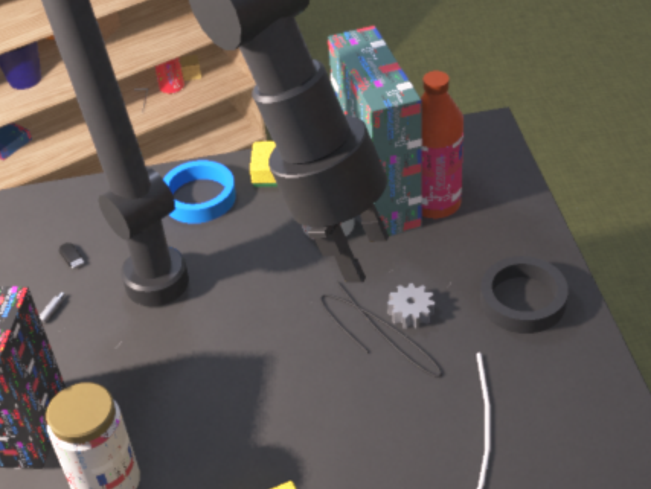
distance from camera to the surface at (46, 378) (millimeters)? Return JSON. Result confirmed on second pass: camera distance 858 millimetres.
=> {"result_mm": 858}
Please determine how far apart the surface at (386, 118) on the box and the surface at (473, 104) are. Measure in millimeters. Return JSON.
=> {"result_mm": 1134}
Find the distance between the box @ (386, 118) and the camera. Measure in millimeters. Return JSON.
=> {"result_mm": 913}
